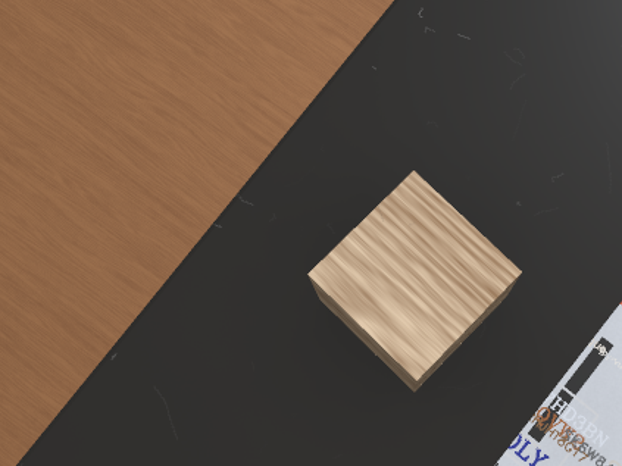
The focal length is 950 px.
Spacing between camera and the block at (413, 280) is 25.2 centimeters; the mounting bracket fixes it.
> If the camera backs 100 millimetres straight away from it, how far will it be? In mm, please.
352 millimetres
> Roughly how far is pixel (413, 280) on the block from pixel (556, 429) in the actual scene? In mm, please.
around 70 millimetres
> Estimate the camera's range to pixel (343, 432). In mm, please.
around 284 millimetres
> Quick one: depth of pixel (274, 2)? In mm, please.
around 1260 millimetres
